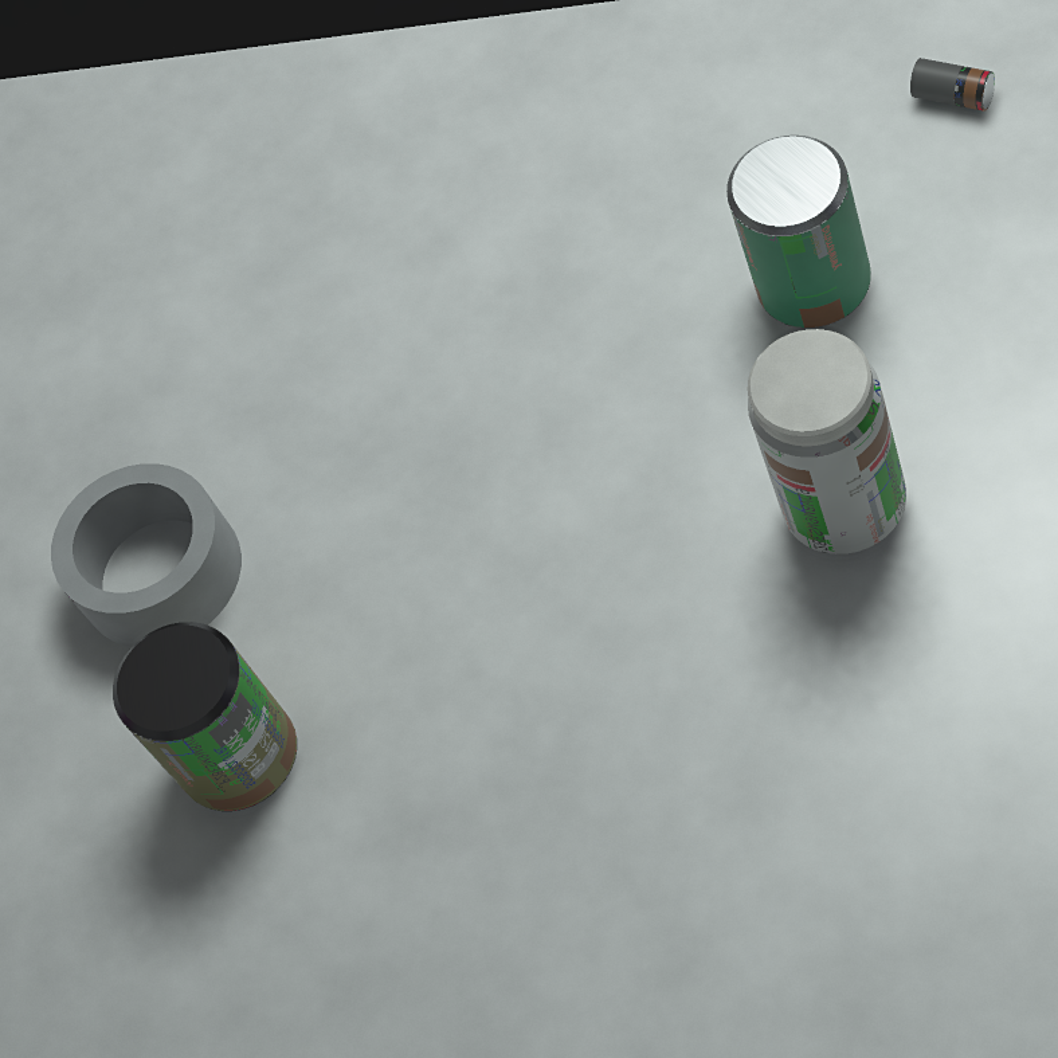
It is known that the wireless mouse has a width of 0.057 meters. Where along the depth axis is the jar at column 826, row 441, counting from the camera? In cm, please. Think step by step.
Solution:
Physical size ≈ 7.4 cm
Endpoints: (765, 462), (889, 420)
Apparent size = √((889 − 765)² + (462 − 420)²) = 131 px
Focal length ≈ 2690 px
Distance = focal length × physical size / apparent size = 2690 × 7.4 / 131 = 152.0 cm
